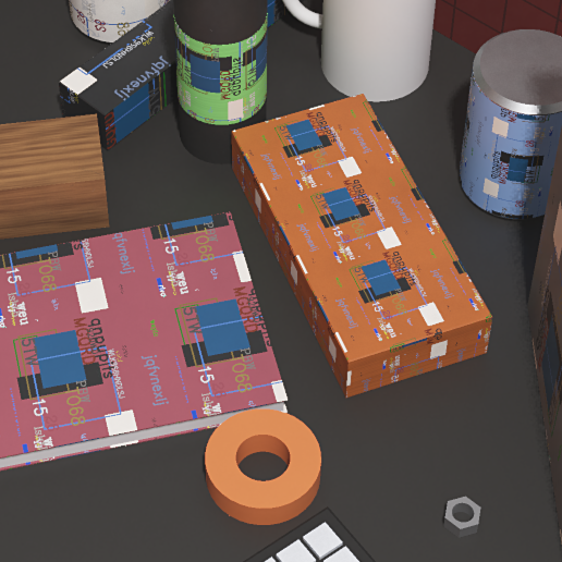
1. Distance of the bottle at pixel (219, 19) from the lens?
113.6 centimetres.
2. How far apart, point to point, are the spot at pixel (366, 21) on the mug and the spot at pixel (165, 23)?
14.8 centimetres.
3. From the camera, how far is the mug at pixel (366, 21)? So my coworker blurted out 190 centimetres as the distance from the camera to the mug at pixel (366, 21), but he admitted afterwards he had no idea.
122.1 centimetres.
